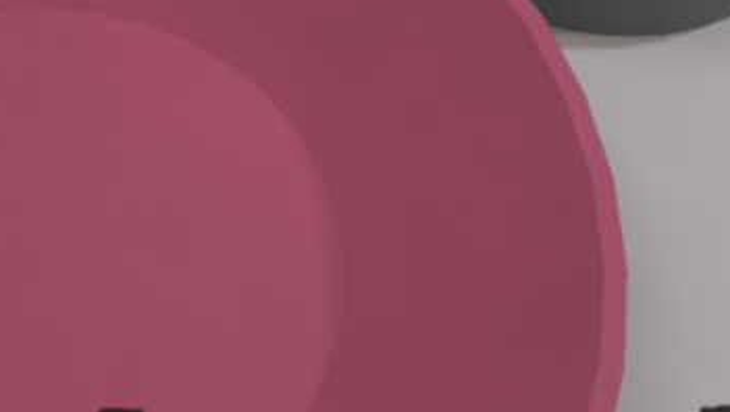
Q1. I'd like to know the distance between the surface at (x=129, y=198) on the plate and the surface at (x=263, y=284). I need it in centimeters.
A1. 2.2 cm

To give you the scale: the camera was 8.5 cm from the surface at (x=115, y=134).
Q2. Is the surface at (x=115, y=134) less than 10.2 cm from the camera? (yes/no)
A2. Yes.

